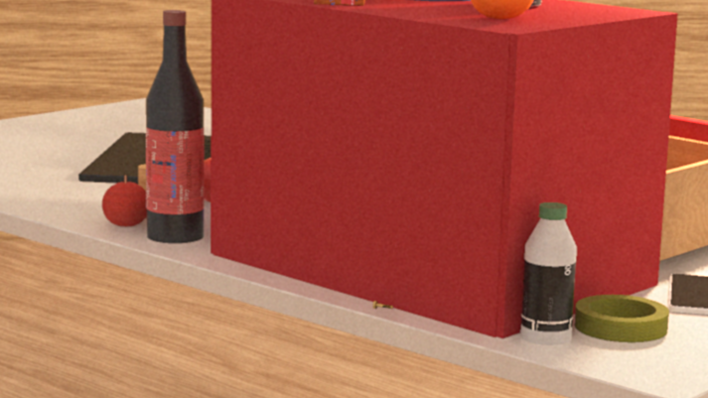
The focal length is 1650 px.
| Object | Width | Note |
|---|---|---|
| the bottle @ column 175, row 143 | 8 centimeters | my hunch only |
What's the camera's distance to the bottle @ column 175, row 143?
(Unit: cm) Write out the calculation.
True span ≈ 7.5 cm
Opposite edges: (146, 127), (204, 127)
Span in pixels = 204 − 146 = 58 px
Depth = focal length × true span ÷ span in pixels = 1650 × 7.5 ÷ 58 = 213.4 cm
